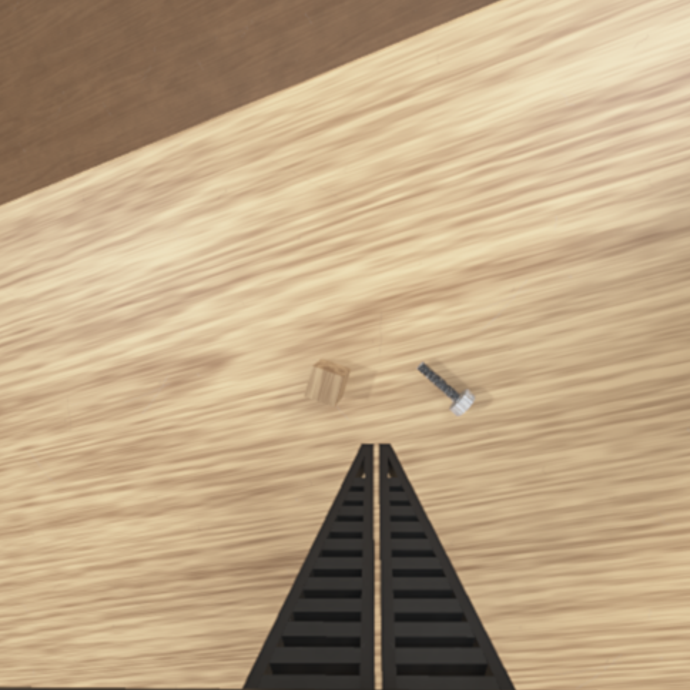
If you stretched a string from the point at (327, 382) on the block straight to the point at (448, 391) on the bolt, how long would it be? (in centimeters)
roughly 6.4 cm
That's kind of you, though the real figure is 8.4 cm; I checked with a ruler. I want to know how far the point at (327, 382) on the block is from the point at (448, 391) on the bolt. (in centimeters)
8.4 cm
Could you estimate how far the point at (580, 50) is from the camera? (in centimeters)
roughly 29 cm
